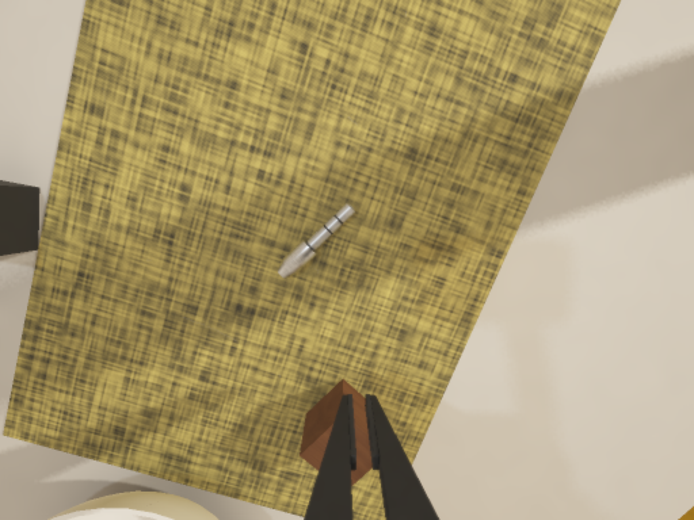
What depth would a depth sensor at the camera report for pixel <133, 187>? Roughly 164 mm
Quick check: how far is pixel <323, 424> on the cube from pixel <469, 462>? Roughly 106 mm
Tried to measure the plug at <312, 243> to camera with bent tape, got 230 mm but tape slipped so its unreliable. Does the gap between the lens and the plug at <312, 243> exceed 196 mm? No
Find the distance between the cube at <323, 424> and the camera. Roughly 163 mm
